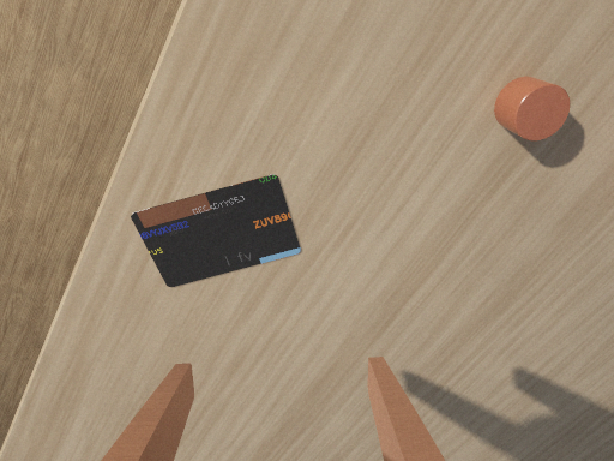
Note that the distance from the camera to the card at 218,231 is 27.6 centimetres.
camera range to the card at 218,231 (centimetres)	27.6
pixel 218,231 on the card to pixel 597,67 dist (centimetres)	24.7
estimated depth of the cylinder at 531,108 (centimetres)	23.1
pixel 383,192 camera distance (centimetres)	27.5
